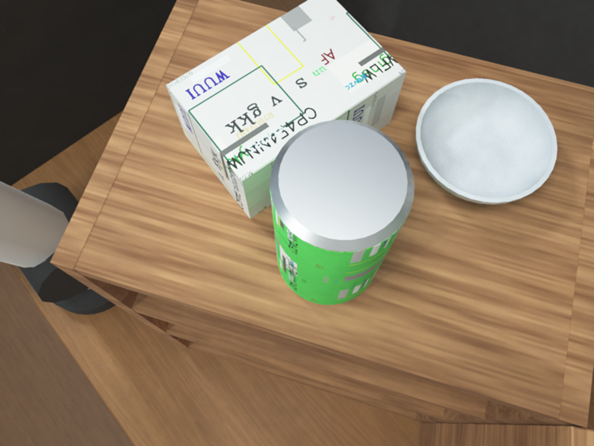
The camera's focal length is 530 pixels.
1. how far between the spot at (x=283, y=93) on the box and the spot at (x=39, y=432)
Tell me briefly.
Close to 162.5 cm.
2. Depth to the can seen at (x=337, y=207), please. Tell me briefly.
23.3 cm from the camera.
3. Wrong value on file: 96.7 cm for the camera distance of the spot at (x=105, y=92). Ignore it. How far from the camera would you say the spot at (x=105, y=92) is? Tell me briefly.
About 105.4 cm from the camera.
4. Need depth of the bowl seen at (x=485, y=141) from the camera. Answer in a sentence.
It's 37.8 cm away.
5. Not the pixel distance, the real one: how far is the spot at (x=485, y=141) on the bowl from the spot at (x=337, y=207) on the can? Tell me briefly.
Close to 19.4 cm.
